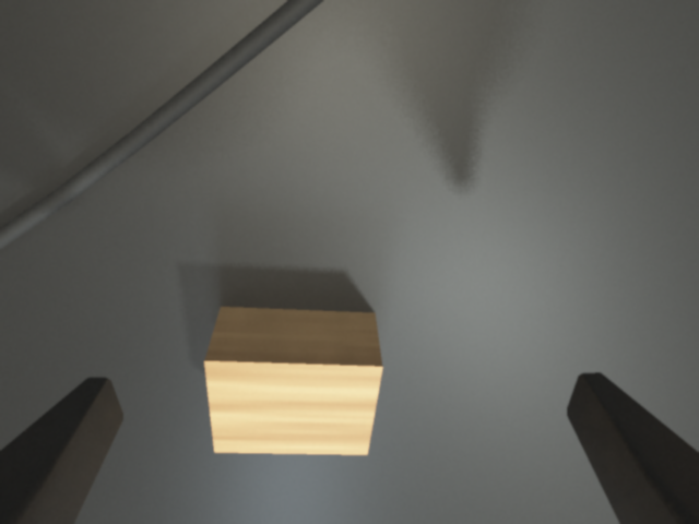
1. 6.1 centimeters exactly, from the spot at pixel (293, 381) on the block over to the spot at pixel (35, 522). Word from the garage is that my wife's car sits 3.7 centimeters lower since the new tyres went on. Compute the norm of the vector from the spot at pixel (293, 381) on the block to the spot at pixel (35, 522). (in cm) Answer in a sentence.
The distance from the spot at pixel (293, 381) on the block to the spot at pixel (35, 522) is 6.1 centimeters.
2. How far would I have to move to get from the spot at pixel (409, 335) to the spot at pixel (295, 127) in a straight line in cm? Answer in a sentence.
Taking depth into account, the spot at pixel (409, 335) and the spot at pixel (295, 127) are 7.1 centimeters apart.
